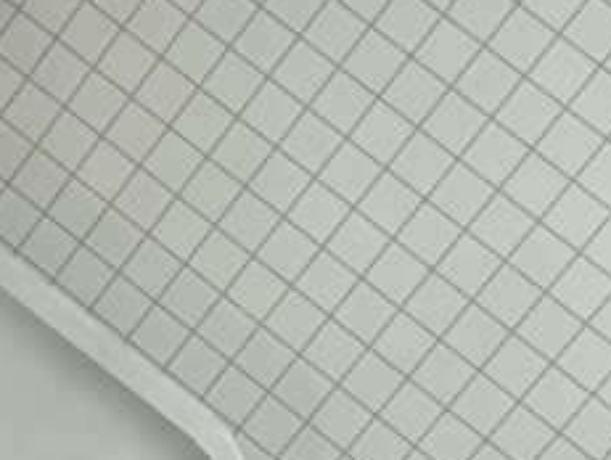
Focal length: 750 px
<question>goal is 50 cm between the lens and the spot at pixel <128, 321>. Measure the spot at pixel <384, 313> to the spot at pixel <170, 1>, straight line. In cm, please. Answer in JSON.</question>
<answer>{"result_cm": 12.8}</answer>
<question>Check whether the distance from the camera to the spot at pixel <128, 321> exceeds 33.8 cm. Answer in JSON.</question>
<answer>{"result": false}</answer>
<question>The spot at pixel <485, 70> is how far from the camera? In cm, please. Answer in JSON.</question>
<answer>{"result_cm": 26.3}</answer>
